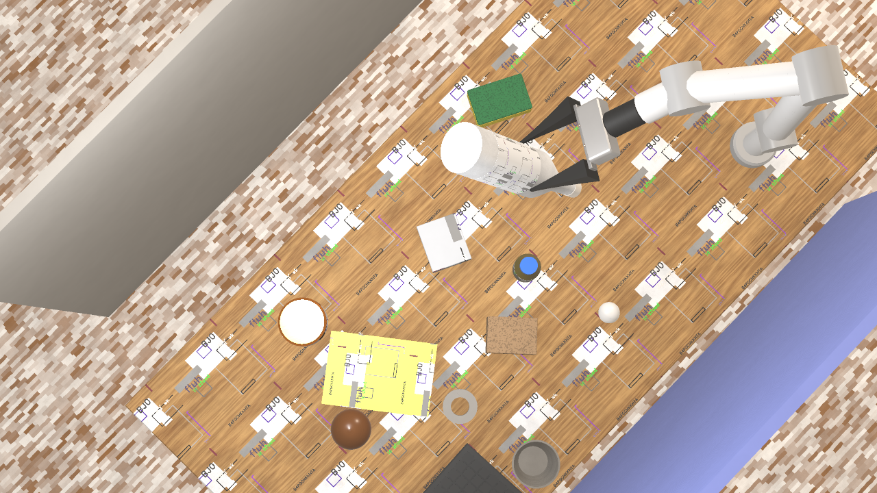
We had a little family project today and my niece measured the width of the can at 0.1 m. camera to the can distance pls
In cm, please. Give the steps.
Real size = 10.0 cm (from the question)
Endpoints: (285, 339), (319, 305)
Apparent size = √((319 - 285)² + (339 - 305)²) = 48 px
Focal length ≈ 1340 px
Depth = focal length · real size / apparent size = 1340 · 10.0 / 48 = 279.2 cm
